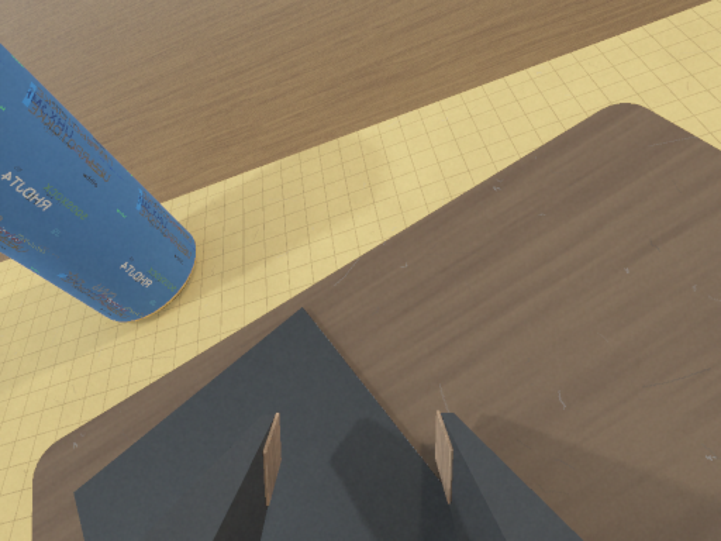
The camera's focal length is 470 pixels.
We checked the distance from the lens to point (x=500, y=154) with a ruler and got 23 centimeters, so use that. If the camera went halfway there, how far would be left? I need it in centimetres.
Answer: 11.5 centimeters
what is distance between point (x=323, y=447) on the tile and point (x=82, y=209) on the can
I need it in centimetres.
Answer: 13.5 centimeters
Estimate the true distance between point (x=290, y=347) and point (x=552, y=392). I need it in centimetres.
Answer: 10.5 centimeters
